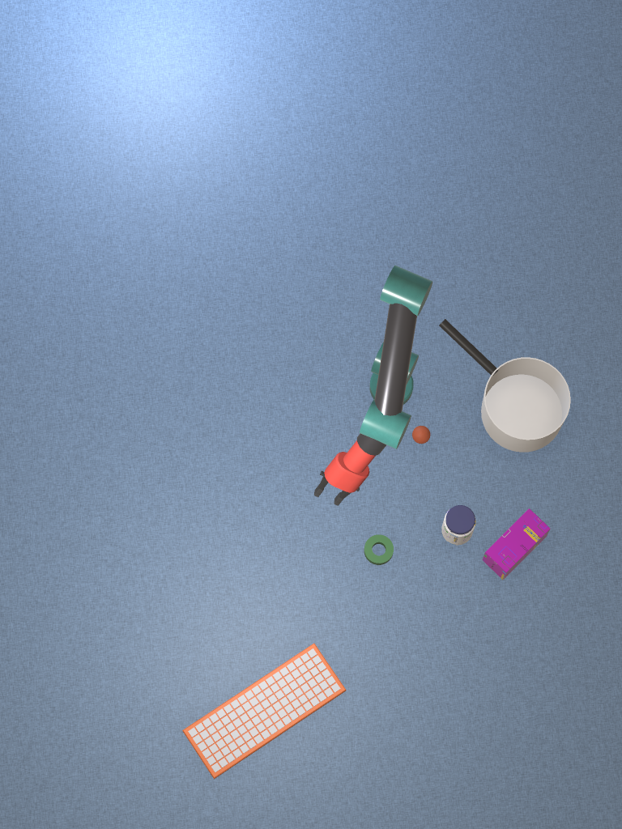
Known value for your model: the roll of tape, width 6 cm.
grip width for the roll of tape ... 6 cm
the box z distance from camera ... 446 cm
